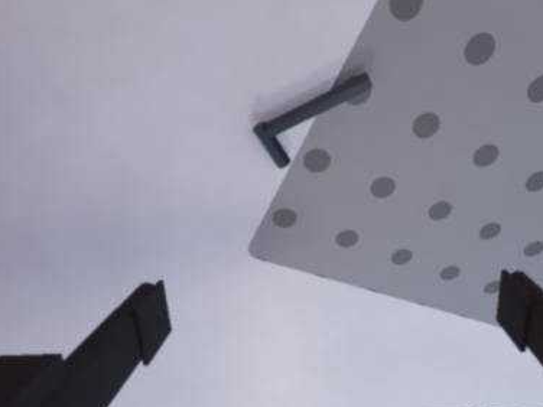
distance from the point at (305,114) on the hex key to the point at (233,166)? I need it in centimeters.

about 5.3cm

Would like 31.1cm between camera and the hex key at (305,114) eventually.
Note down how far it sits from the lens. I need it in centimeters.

about 20.5cm

